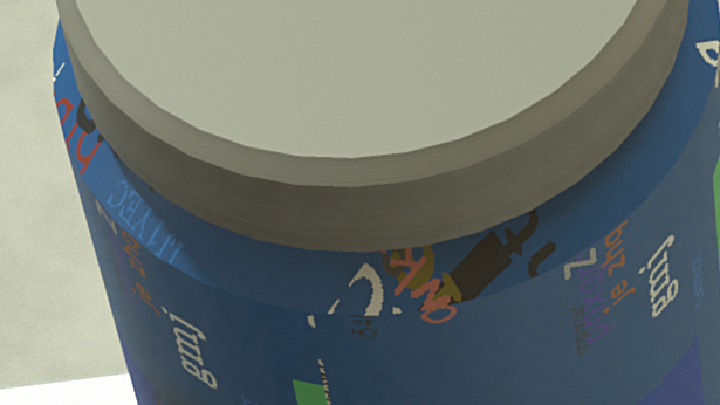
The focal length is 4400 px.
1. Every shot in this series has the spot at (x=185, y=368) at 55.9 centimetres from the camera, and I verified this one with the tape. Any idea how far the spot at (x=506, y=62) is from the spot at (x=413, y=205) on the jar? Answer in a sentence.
The segment joining the spot at (x=413, y=205) on the jar and the spot at (x=506, y=62) has a length of 2 centimetres.
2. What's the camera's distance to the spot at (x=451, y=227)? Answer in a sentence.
The spot at (x=451, y=227) has a depth from the camera of 52.3 centimetres.
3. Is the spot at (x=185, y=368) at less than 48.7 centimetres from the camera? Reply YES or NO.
NO
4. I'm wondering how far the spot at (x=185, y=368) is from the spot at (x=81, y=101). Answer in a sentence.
The Euclidean distance from the spot at (x=81, y=101) to the spot at (x=185, y=368) measures 3.7 centimetres.
